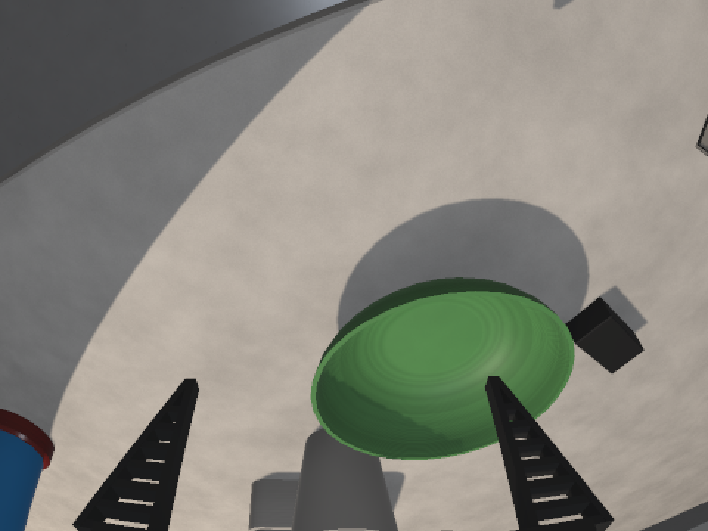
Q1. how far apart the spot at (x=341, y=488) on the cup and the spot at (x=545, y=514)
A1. ~26.4 cm

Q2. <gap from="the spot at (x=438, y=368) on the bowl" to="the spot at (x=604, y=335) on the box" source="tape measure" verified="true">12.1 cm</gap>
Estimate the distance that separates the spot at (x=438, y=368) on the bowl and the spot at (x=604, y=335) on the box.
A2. 12.1 cm

